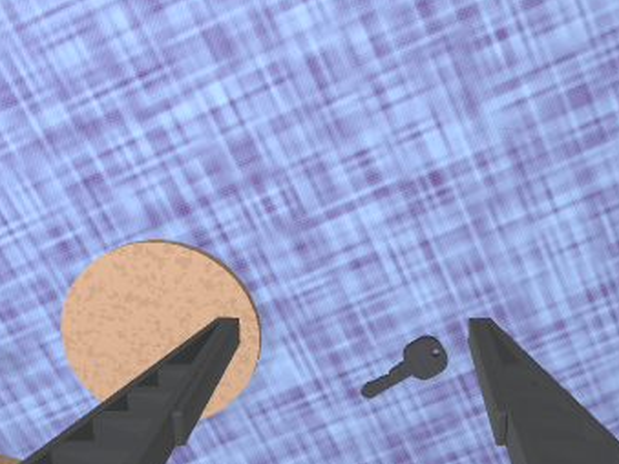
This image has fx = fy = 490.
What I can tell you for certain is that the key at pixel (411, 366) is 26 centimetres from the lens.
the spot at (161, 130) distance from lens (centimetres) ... 24.5
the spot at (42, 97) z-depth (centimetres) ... 24.9
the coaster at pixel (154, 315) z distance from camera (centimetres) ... 27.3
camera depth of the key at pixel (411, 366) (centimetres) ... 26
